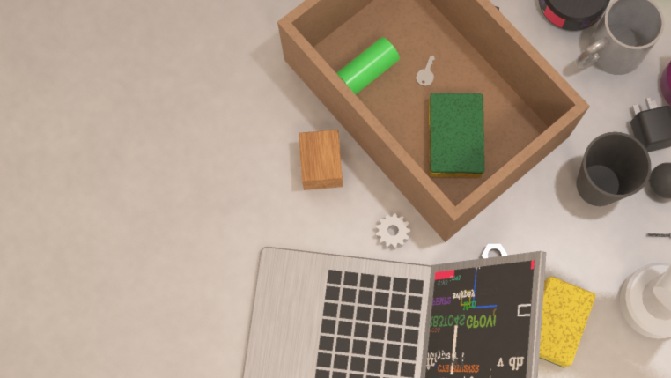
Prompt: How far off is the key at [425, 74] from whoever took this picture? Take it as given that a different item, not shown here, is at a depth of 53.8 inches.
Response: 50 inches

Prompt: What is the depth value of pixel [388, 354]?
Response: 46.5 inches

